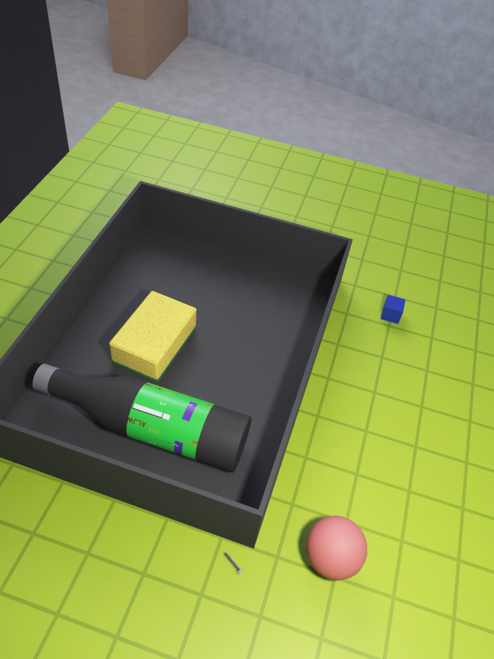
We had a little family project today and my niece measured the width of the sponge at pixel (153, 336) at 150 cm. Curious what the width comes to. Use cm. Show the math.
150 cm can't be right, so I'll go by the picture.
Distance ≈ 71.1 cm
Endpoints: (129, 318), (178, 352)
Size in the image = √((178 - 129)² + (352 - 318)²) = 60 px
Focal length ≈ 600 px
Real size = distance × size in the image / focal length = 71.1 × 60 / 600 = 7.1 cm
